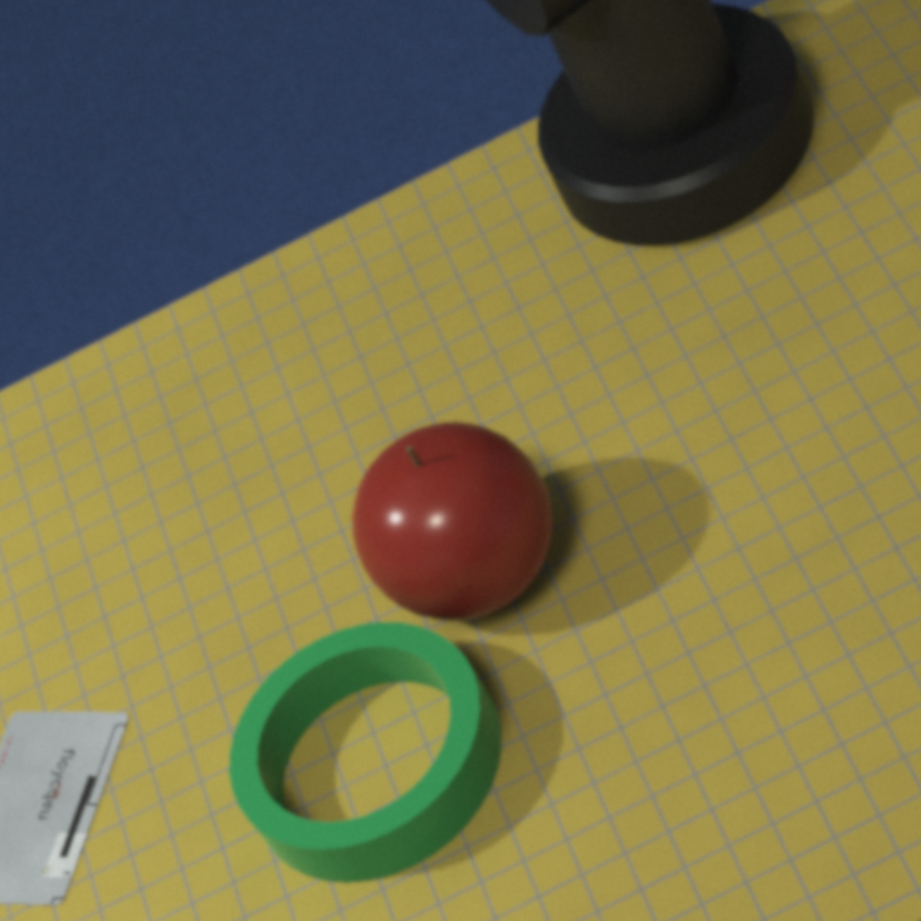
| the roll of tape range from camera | 103.4 centimeters |
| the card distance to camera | 112.3 centimeters |
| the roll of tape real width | 9.7 centimeters |
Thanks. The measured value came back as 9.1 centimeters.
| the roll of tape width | 9.1 centimeters |
